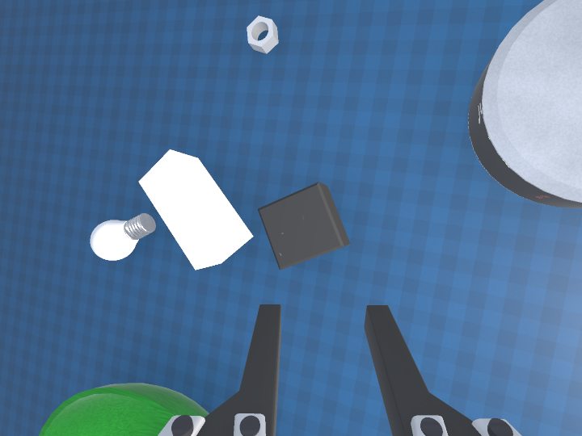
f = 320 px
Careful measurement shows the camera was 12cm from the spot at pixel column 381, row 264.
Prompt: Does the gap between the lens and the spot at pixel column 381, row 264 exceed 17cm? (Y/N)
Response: N

